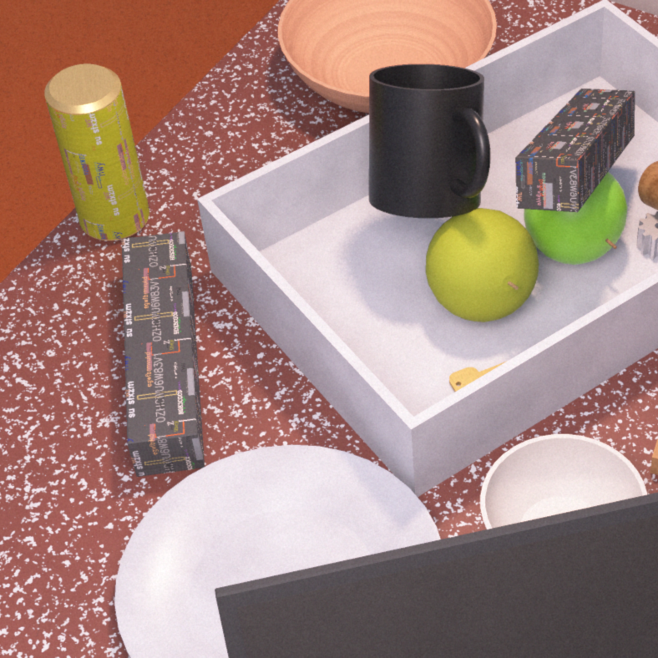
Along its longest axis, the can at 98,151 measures 0.14 m.
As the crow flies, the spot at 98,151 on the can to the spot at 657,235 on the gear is 0.41 m.
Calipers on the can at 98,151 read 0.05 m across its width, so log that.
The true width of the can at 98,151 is 0.05 m.
